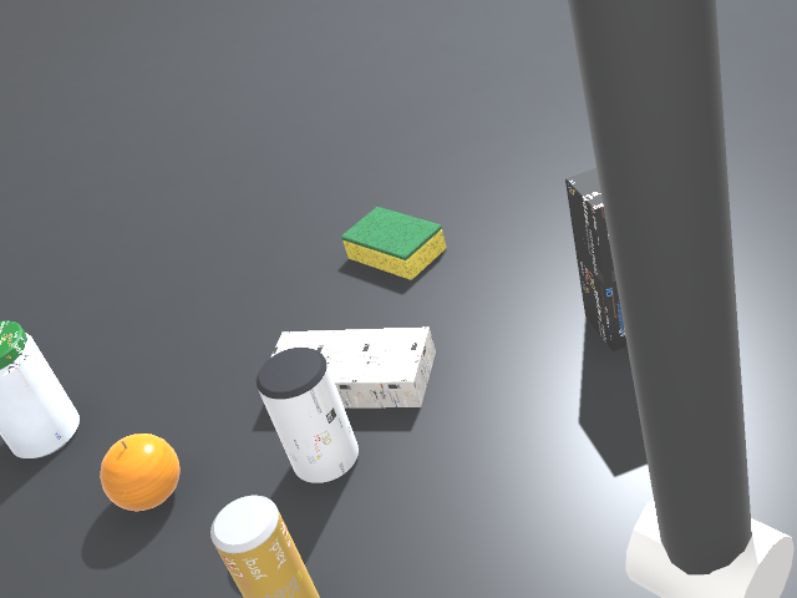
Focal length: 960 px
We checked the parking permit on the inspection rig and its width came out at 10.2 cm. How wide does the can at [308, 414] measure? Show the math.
Depth: about 87.4 cm
Opposite edges: (275, 428), (341, 402)
Size in pixels = sqrt((341 - 275)^2 + (428 - 402)^2) = 71 px
Actual size = depth * size in pixels / focal length = 87.4 * 71 / 960 = 6.5 cm
